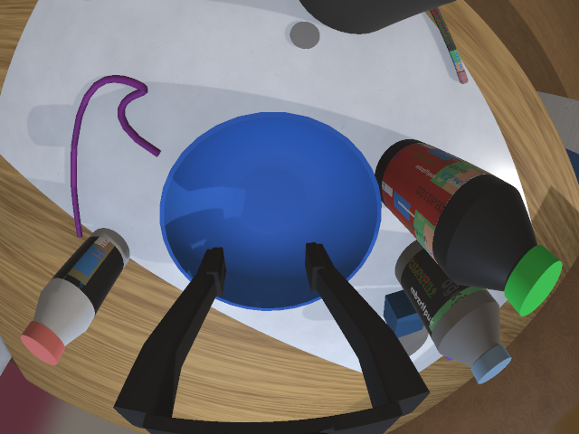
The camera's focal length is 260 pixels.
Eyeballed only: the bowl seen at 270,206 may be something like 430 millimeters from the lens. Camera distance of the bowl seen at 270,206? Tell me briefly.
197 millimeters from the camera.
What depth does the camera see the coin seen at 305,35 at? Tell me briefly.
Looks like 145 millimeters.
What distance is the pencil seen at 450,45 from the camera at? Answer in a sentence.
It's 148 millimeters away.
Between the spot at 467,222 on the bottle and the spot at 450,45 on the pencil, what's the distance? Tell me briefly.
Estimated: 149 millimeters.
